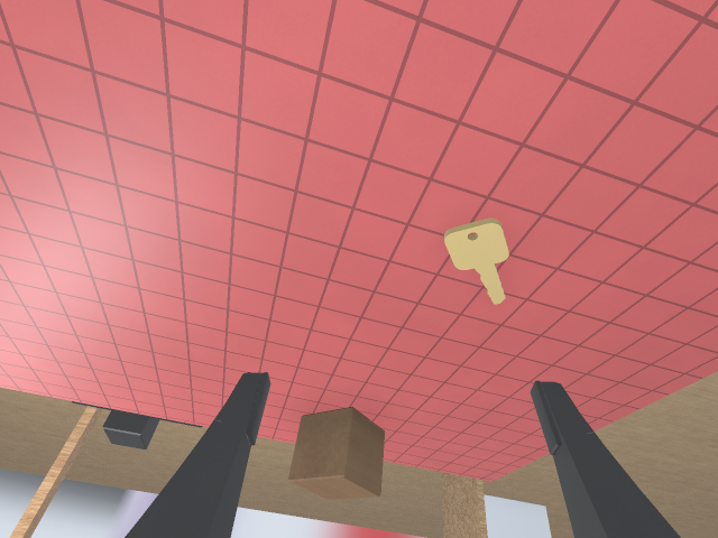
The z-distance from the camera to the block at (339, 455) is 0.26 m.
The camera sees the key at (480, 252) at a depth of 0.156 m.
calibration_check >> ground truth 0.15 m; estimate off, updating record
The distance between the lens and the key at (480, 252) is 0.15 m.
